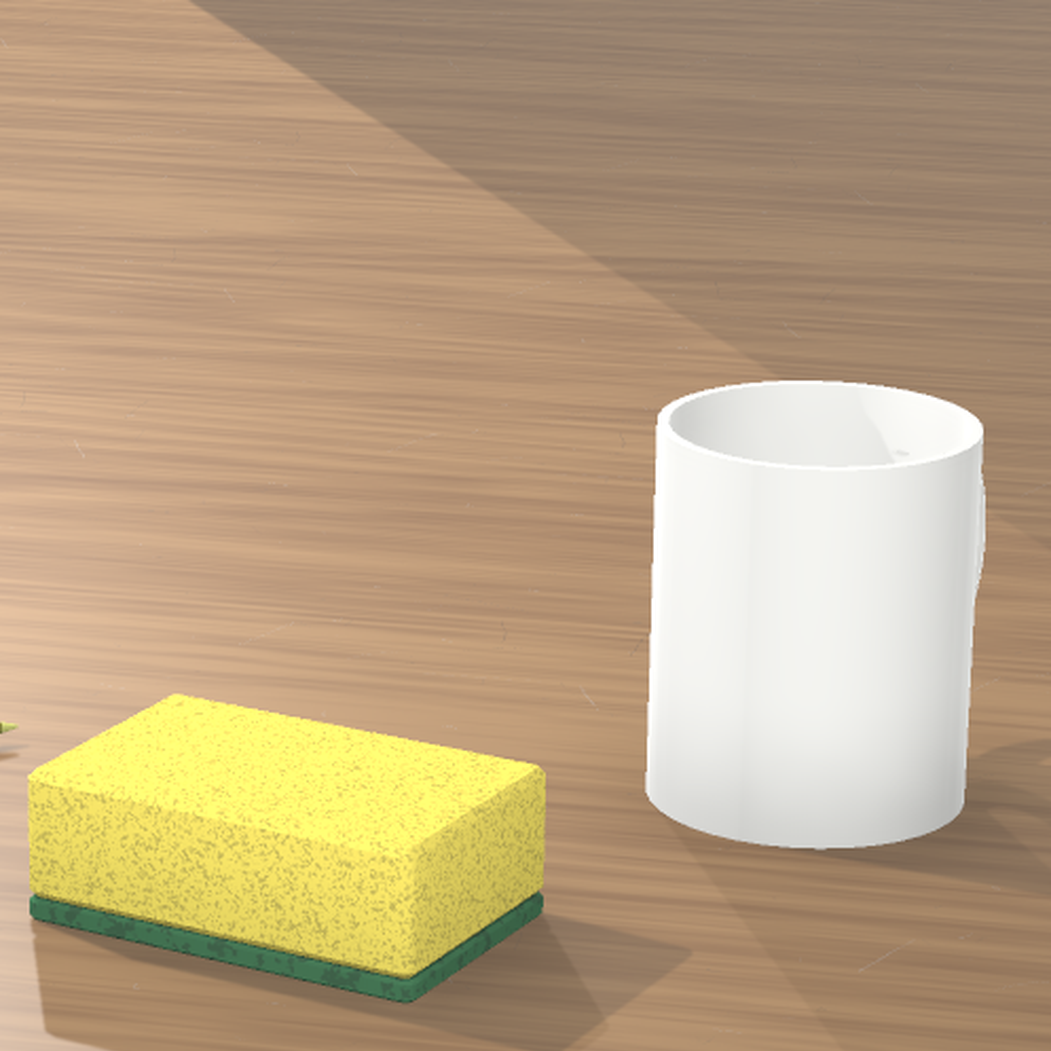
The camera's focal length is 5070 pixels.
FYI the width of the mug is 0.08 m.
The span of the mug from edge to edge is 0.08 m.
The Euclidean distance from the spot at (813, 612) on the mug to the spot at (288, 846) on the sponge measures 0.16 m.
